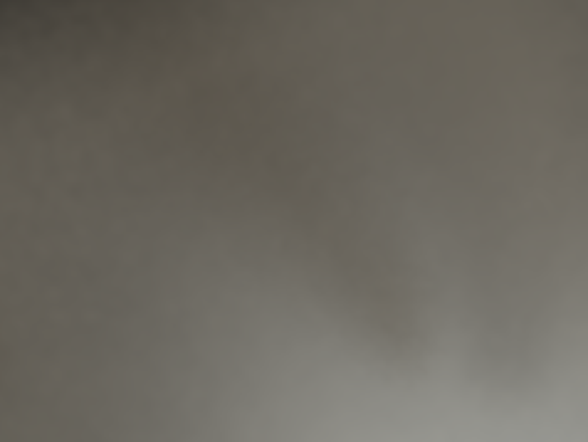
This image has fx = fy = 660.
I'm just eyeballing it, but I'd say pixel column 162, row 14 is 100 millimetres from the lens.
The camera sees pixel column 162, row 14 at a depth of 145 millimetres.
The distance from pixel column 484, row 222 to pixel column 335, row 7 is 58 millimetres.
